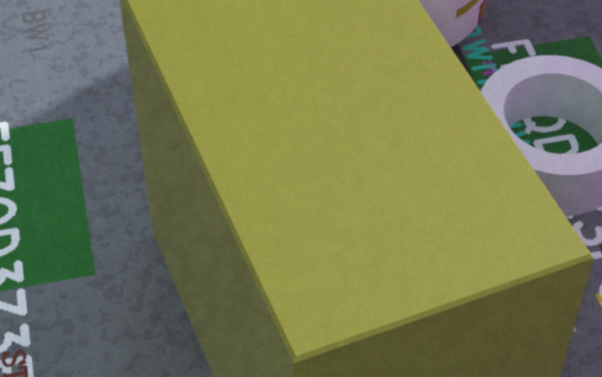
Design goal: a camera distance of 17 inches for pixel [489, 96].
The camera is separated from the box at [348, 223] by 10 inches.
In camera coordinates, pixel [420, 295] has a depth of 10 inches.
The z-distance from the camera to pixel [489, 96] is 15 inches.
